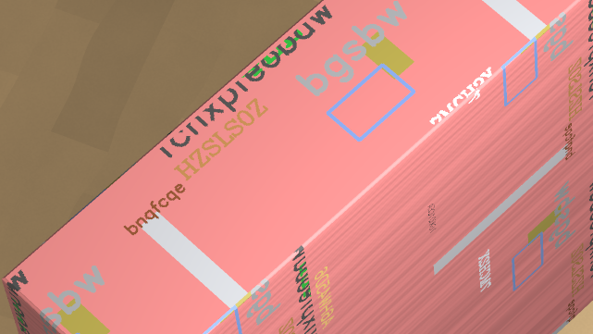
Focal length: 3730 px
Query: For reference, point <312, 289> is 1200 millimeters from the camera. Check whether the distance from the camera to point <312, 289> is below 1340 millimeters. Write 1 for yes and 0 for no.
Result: 1
